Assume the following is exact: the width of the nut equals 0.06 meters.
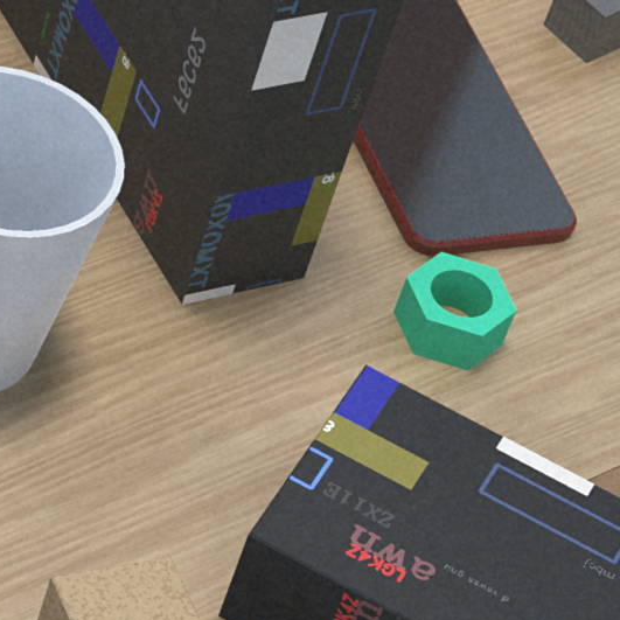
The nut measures 0.06 meters across.
